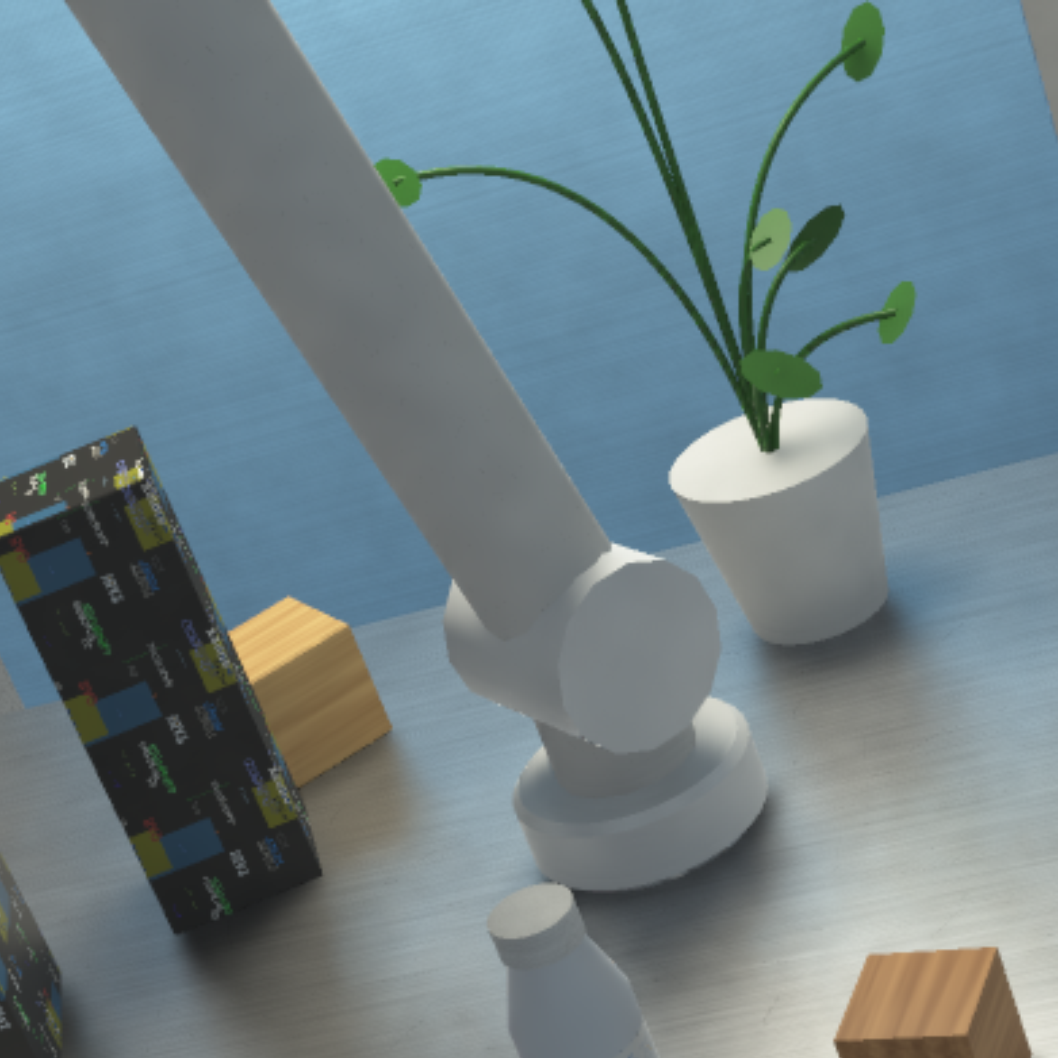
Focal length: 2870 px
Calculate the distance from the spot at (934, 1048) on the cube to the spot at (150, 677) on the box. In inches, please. 16.5
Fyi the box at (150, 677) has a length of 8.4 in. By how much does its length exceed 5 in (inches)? 3.4
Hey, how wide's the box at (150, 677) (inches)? 2.9
